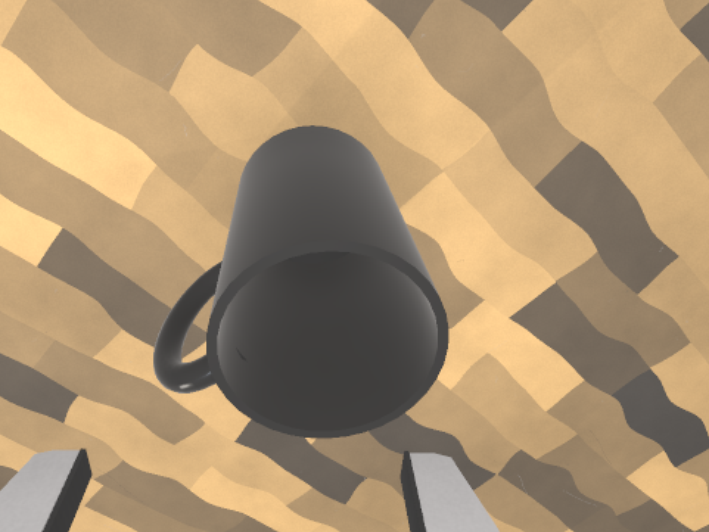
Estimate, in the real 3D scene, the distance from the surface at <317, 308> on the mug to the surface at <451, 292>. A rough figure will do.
approx. 0.08 m
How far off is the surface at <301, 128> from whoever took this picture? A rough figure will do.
approx. 0.23 m
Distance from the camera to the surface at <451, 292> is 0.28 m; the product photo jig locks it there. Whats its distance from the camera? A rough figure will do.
0.28 m
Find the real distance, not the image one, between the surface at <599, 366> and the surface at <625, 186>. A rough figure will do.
approx. 0.11 m
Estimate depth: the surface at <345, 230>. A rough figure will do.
approx. 0.14 m
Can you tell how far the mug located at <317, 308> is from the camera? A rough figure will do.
approx. 0.22 m
